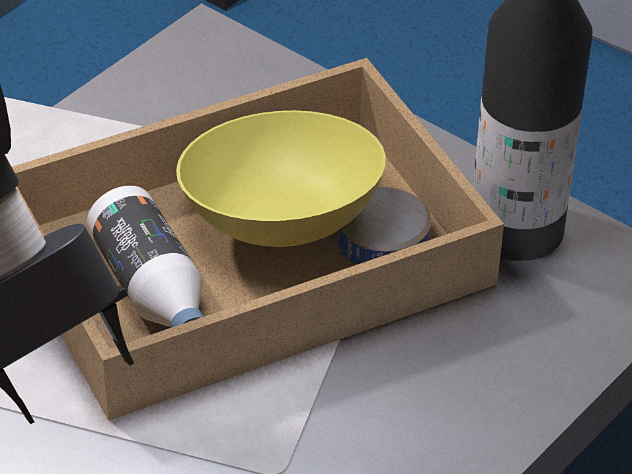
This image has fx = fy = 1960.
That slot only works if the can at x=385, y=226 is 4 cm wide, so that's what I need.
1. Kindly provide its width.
9 cm
